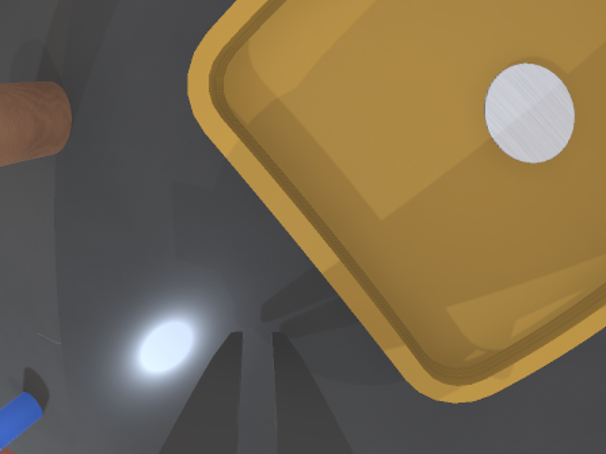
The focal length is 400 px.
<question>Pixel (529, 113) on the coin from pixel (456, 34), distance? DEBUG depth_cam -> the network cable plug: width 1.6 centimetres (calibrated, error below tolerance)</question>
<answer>about 2.7 centimetres</answer>
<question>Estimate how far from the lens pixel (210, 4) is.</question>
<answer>about 10.5 centimetres</answer>
